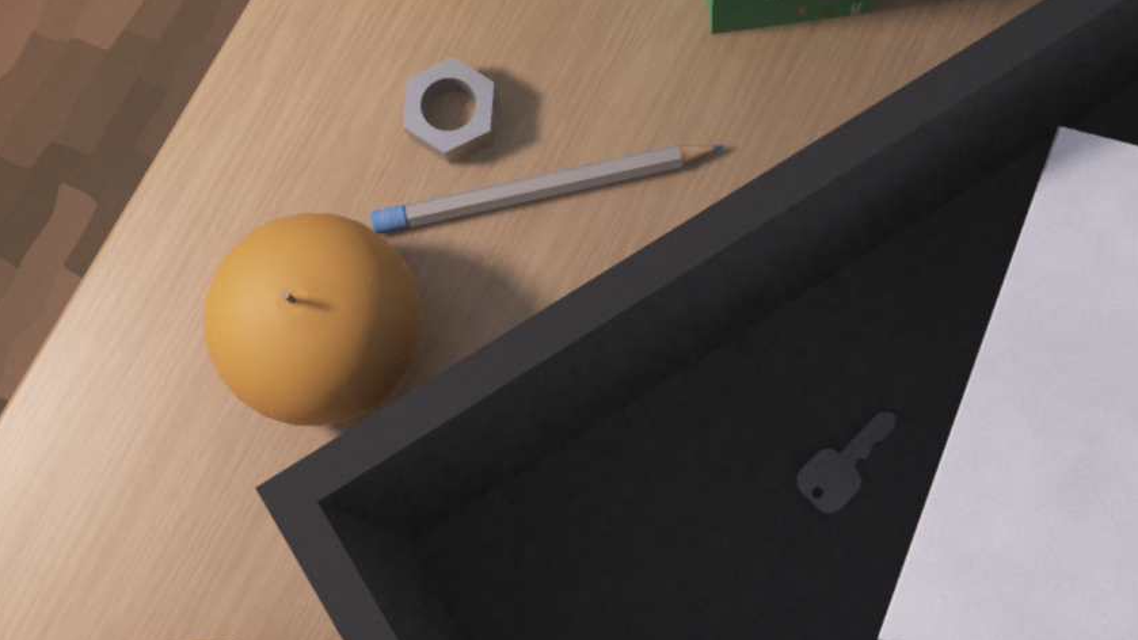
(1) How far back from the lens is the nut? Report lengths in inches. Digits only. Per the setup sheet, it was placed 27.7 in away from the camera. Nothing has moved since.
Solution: 27.7
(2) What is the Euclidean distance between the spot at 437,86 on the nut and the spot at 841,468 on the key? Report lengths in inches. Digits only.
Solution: 8.4
